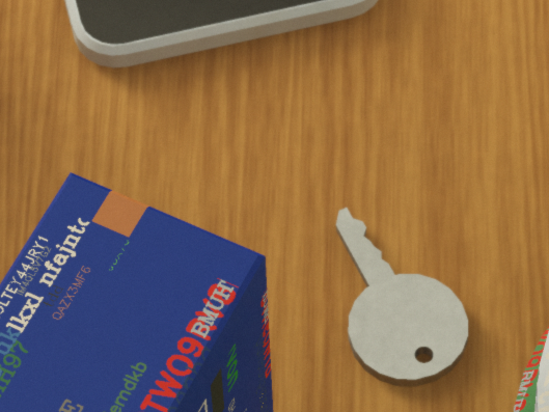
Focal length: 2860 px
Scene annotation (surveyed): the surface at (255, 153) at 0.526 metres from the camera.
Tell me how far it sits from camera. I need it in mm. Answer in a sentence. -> The z-distance from the camera to the surface at (255, 153) is 526 millimetres.
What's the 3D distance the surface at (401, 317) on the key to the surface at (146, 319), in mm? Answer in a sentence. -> The segment joining the surface at (401, 317) on the key and the surface at (146, 319) has a length of 159 millimetres.
